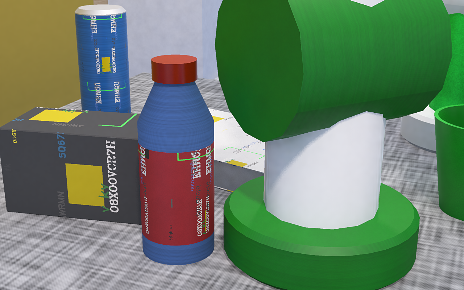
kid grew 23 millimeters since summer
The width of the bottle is 50 millimeters.
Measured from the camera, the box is 501 millimeters away.
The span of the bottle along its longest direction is 142 millimeters.
